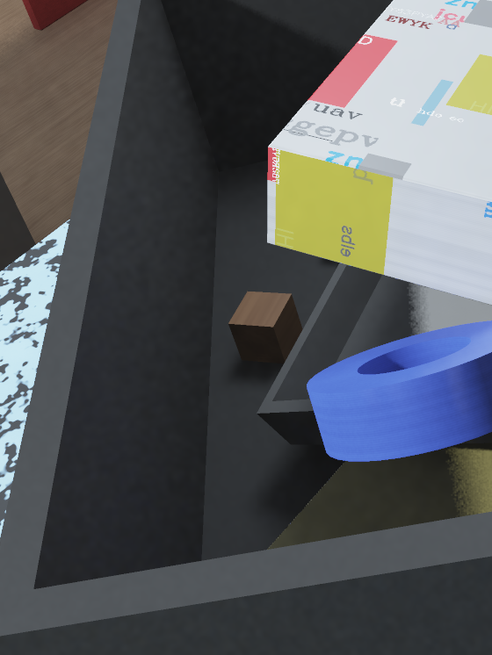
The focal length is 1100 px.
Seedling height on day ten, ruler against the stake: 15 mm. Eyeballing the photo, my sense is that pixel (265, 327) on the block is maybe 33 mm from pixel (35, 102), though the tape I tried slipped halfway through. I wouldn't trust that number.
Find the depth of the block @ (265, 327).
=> ~448 mm.
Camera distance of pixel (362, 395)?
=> ~278 mm.
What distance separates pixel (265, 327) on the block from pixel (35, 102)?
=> ~2251 mm.
